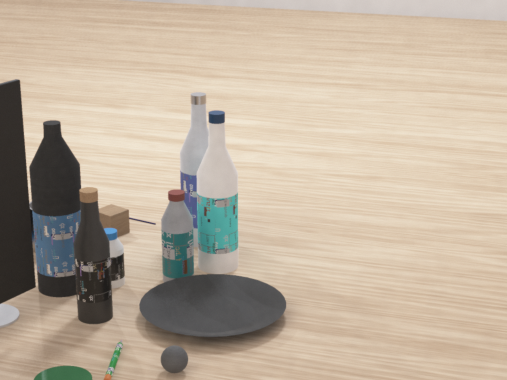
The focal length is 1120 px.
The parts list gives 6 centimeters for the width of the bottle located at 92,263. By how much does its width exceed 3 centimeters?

3 centimeters

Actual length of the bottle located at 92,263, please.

24 centimeters

